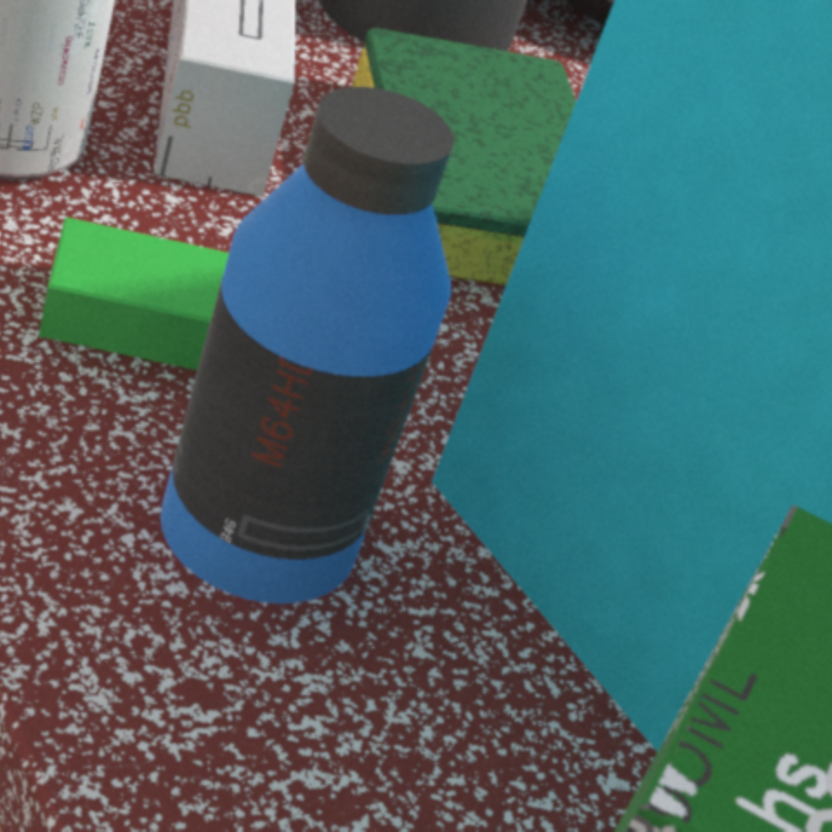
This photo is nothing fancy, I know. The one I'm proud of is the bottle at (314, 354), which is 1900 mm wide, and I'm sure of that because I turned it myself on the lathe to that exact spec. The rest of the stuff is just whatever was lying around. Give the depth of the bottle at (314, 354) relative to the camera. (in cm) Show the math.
1900 mm can't be right, so I'll go by the picture.
Actual size ≈ 4.9 cm
Endpoints: (214, 310), (420, 378)
Size in pixels = √((420 - 214)² + (378 - 310)²) = 217 px
Focal length ≈ 1910 px
Depth = focal length · actual size / size in pixels = 1910 · 4.9 / 217 = 43.1 cm
